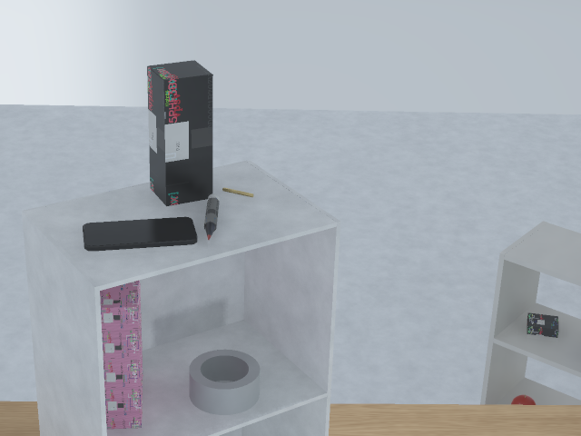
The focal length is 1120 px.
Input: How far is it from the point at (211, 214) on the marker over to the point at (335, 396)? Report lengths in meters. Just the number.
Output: 2.31
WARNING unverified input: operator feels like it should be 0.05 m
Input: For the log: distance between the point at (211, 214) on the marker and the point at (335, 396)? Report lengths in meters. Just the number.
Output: 2.31
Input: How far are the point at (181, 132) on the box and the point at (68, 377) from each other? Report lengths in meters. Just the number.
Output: 0.39
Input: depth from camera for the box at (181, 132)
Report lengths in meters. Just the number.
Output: 1.64
